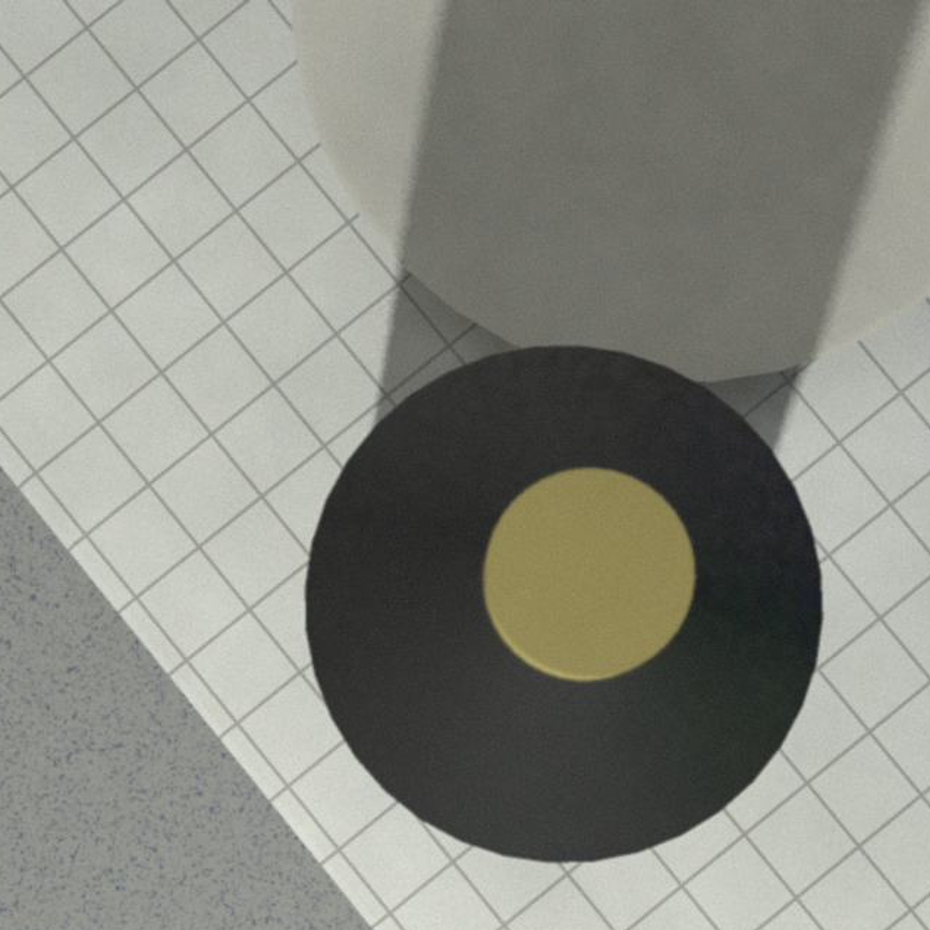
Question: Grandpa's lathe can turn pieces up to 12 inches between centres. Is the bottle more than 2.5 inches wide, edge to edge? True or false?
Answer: True

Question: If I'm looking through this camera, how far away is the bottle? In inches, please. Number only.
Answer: 17.4

